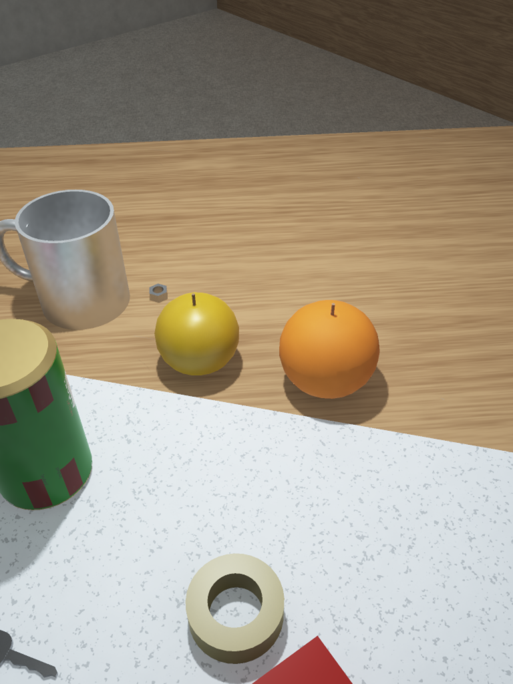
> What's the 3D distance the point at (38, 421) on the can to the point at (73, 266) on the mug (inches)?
7.1 inches
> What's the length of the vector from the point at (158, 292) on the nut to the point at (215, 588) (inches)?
11.8 inches
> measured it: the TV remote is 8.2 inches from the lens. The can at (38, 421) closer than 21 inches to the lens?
Yes
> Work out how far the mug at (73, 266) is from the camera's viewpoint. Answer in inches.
20.4 inches
